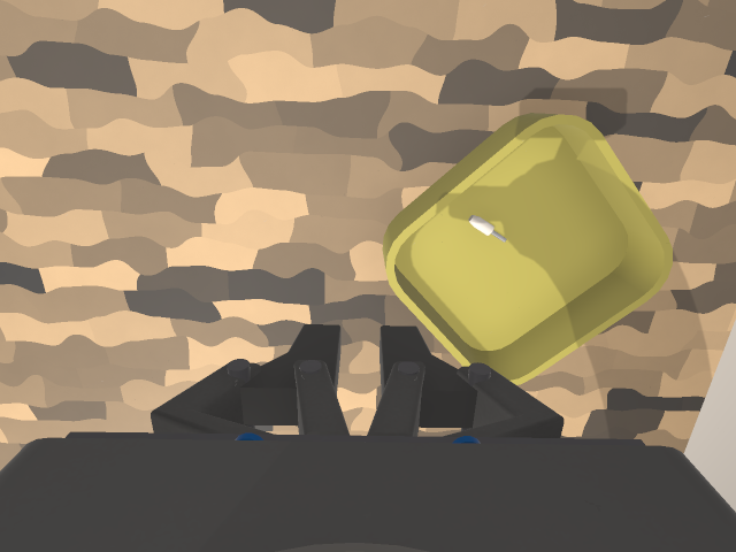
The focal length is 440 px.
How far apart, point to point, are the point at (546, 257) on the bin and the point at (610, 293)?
~6.5 cm
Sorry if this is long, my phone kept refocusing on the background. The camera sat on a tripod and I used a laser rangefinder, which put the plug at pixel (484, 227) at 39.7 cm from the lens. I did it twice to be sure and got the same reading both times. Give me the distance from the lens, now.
39.7 cm
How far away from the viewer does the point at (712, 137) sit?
~38.5 cm
